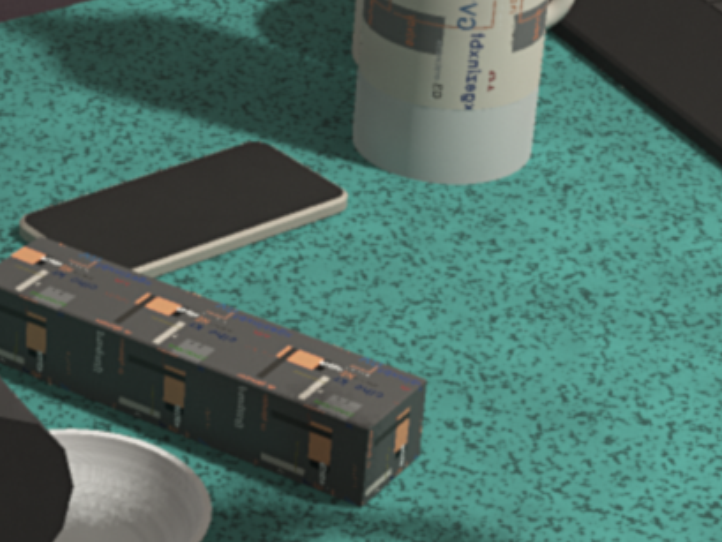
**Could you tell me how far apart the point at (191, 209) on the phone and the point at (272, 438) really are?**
208 millimetres.

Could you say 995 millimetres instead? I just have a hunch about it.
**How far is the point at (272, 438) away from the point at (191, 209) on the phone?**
208 millimetres.

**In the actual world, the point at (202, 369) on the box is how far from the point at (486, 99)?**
275 millimetres.

